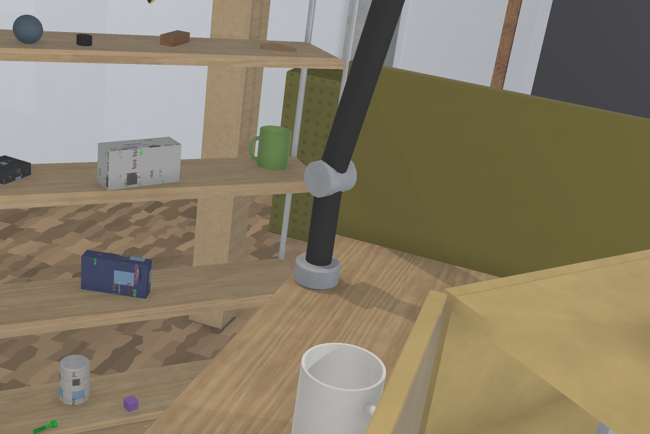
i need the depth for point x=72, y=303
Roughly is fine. 1.9 meters
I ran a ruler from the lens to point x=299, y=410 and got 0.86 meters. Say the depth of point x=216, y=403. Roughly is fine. 0.97 meters
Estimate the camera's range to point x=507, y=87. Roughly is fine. 4.51 meters
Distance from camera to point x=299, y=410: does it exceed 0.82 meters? yep
